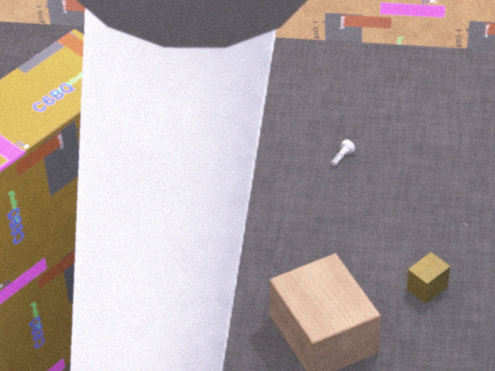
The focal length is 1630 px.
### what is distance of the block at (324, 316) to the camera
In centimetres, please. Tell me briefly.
118.8 centimetres from the camera.

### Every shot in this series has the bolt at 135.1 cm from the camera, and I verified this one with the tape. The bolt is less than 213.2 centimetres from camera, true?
yep

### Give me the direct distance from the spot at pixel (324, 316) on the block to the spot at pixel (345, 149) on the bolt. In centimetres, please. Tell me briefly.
21.3 centimetres

